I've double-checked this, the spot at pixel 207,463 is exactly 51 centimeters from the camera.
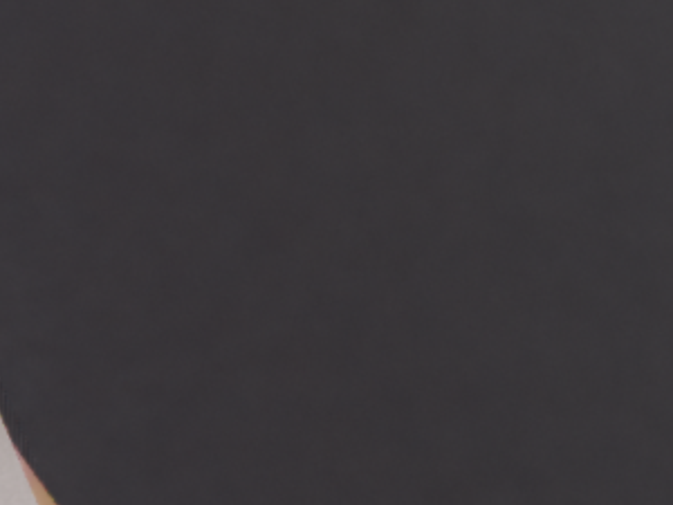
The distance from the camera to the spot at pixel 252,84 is 46 centimeters.
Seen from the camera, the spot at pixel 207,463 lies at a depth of 51 centimeters.
